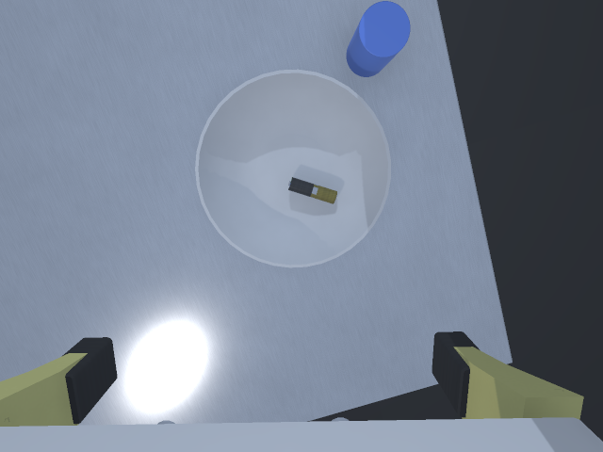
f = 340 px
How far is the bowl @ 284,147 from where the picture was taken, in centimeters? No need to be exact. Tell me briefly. It's 36 cm away.
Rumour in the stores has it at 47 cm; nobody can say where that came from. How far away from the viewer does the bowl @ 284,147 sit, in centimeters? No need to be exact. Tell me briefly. Its depth is about 36 cm.
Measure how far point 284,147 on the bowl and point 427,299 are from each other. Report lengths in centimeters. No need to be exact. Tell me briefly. About 24 cm.
